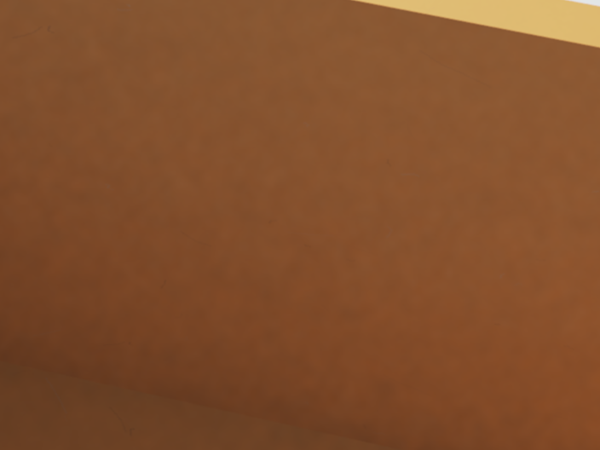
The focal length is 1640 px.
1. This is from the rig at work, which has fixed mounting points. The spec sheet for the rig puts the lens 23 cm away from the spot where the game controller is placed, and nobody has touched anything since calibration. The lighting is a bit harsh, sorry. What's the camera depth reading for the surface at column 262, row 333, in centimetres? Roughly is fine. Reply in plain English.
Seen from the camera, the surface at column 262, row 333 lies at a depth of 41 cm.
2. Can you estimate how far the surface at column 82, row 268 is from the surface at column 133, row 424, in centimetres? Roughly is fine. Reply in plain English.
Between the surface at column 133, row 424 and the surface at column 82, row 268, the distance is 8 cm.
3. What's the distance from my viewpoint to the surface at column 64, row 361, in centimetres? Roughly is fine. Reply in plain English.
In camera coordinates, the surface at column 64, row 361 has a depth of 46 cm.
